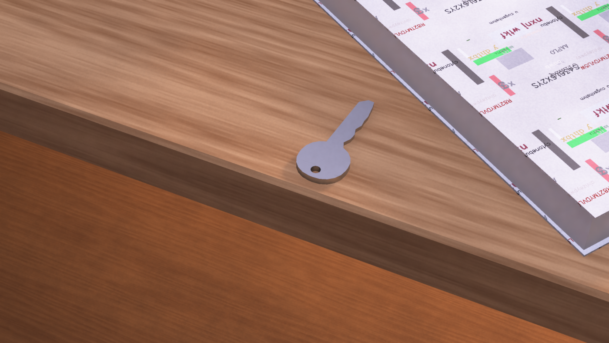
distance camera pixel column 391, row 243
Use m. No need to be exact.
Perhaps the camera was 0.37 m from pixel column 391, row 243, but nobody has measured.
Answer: 0.45 m.
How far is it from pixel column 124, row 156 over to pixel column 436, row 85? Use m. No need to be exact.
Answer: 0.13 m.
